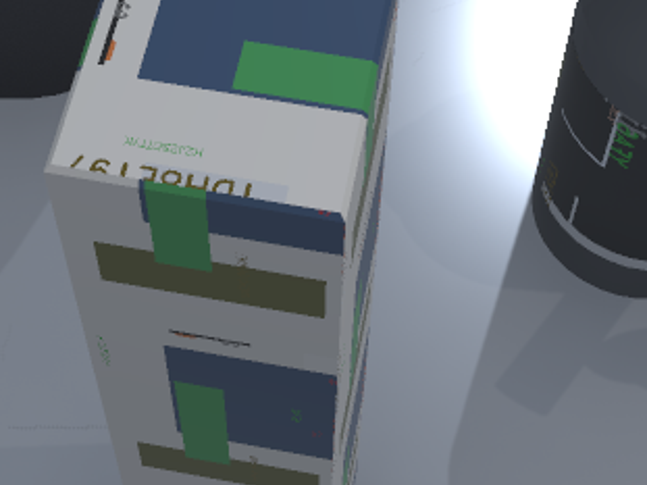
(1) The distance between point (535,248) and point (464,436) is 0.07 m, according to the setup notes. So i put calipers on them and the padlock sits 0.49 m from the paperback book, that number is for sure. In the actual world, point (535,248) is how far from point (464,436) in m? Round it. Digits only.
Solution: 0.07
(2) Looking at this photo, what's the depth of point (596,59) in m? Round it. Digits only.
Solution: 0.43
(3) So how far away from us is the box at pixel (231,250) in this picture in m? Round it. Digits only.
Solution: 0.26
